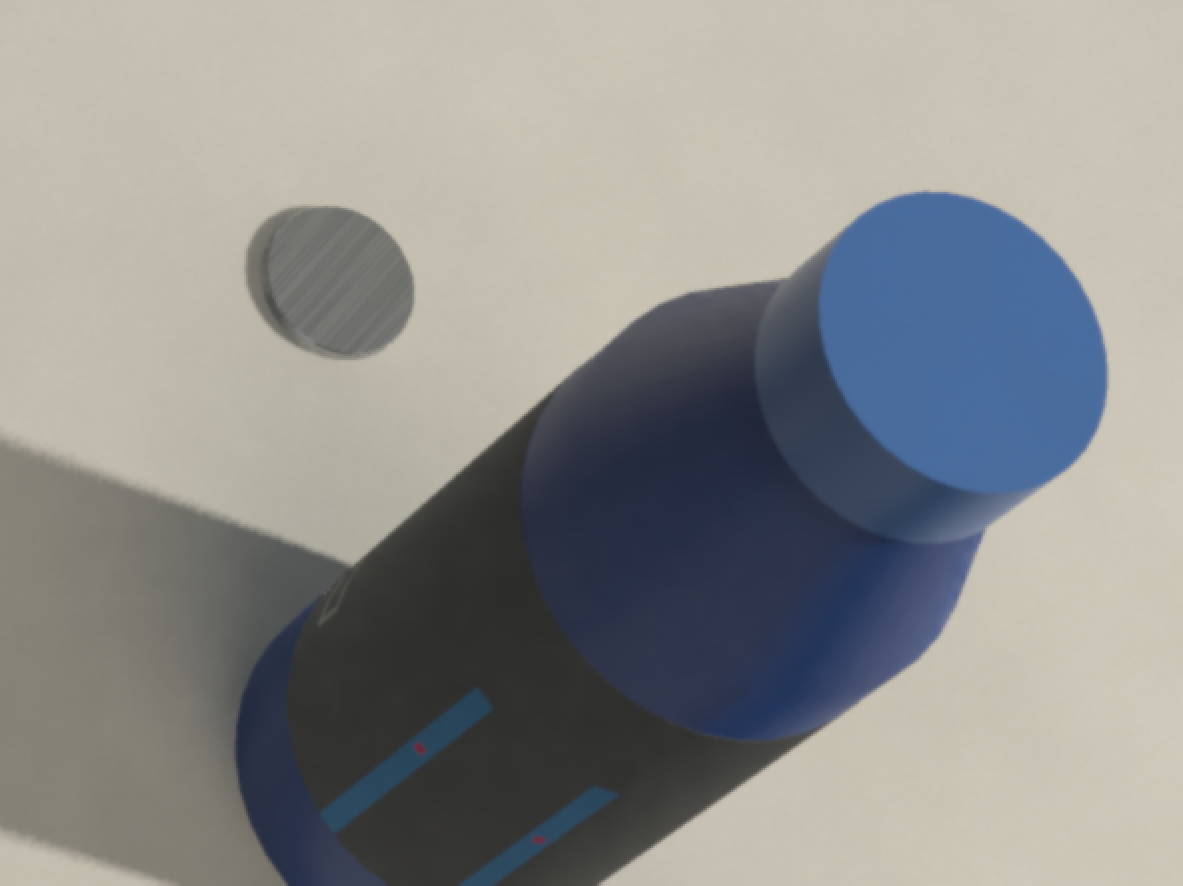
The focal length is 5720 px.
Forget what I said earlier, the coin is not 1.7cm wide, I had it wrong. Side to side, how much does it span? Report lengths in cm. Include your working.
Depth ≈ 64.9 cm
Opposite edges: (281, 227), (393, 338)
Size in pixels = √((393 - 281)² + (338 - 227)²) = 158 px
Real size = depth × size in pixels / focal length = 64.9 × 158 / 5720 = 1.8 cm
